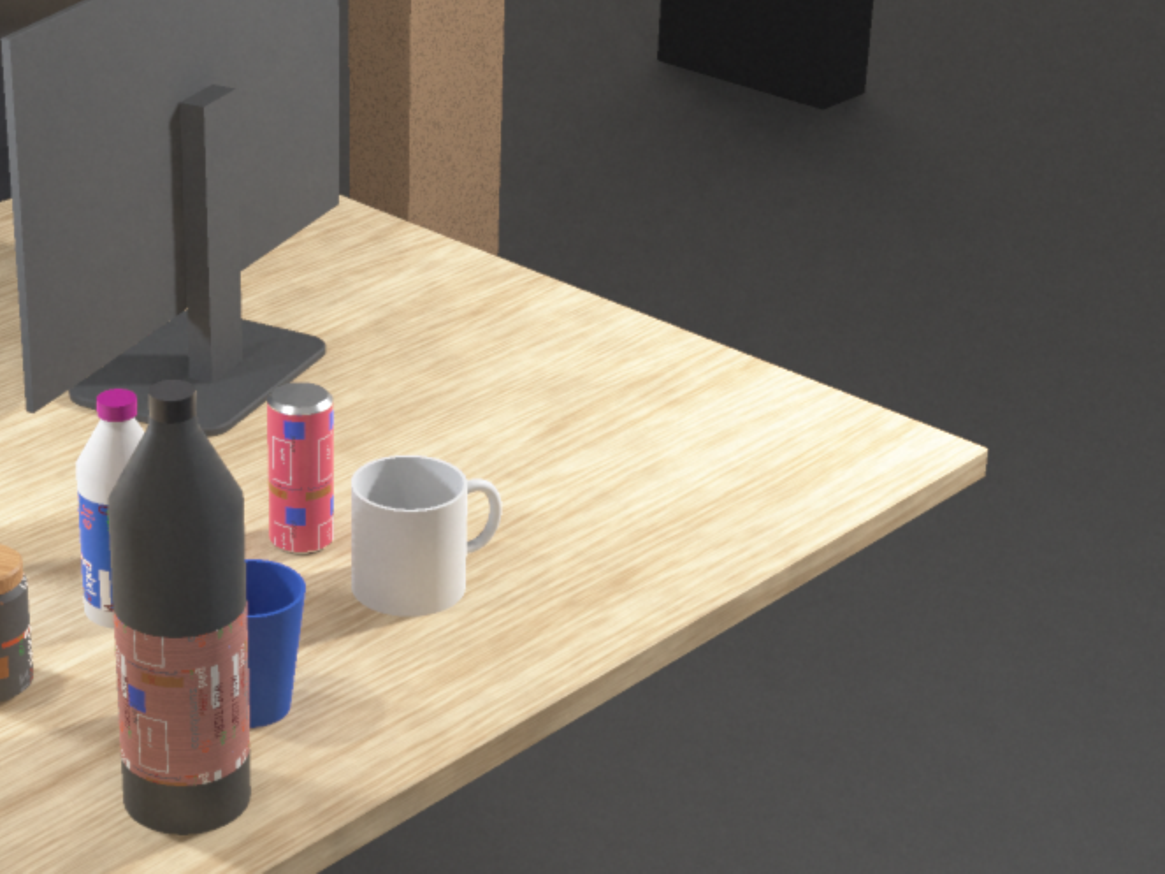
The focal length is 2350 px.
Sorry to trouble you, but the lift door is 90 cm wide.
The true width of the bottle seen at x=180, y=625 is 9 cm.
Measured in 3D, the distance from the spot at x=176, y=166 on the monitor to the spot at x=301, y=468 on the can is 35 cm.
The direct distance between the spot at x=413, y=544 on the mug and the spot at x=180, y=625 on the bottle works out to 33 cm.
